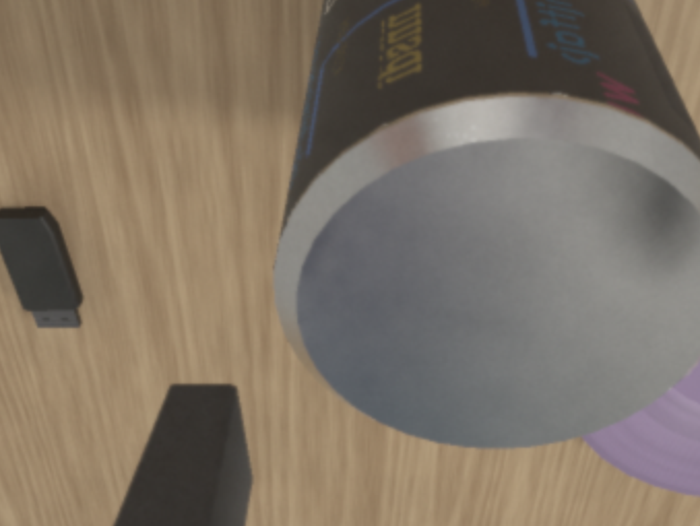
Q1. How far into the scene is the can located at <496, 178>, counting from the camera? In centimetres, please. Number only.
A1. 12

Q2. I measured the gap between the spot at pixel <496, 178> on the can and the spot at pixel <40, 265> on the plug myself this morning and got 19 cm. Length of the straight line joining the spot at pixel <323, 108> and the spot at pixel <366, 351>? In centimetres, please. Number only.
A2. 4

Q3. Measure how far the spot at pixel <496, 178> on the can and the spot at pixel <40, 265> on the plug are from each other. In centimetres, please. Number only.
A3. 19

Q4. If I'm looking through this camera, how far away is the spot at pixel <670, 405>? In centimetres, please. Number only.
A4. 30

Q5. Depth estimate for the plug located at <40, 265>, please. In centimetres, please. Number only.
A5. 27

